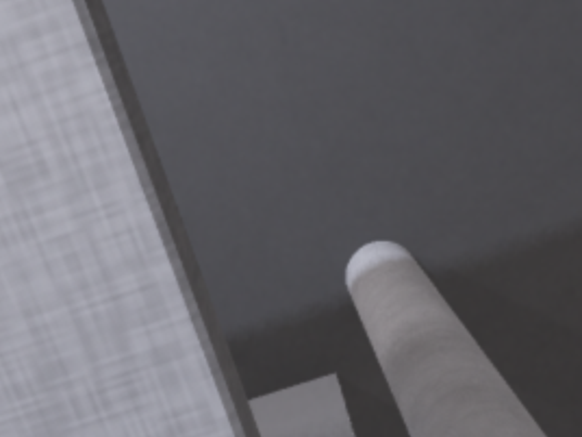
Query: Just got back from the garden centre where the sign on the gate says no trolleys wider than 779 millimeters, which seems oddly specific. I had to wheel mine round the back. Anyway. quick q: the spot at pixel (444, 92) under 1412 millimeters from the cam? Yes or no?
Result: Yes
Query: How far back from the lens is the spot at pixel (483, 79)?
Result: 1085 millimeters
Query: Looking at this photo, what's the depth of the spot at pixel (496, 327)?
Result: 1156 millimeters
